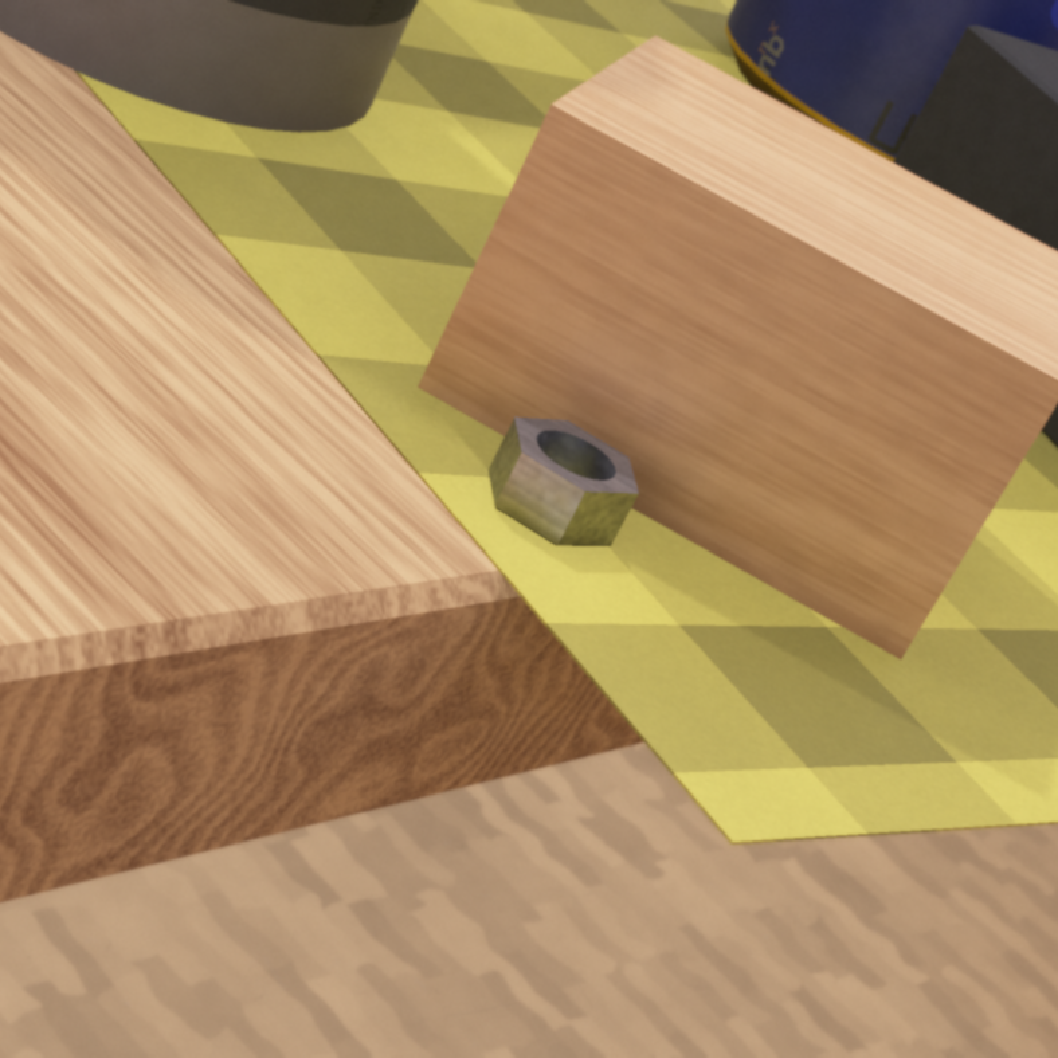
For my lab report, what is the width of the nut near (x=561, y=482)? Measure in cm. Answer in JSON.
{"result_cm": 1.4}

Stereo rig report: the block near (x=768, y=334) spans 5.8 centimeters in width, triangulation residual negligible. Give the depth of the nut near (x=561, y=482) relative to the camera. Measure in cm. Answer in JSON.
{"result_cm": 25}

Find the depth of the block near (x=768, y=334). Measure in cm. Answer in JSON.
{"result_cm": 25.6}

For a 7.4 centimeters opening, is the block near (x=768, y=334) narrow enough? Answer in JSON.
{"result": true}

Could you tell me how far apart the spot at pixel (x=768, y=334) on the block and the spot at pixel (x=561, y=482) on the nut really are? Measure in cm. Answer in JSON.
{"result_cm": 2.7}

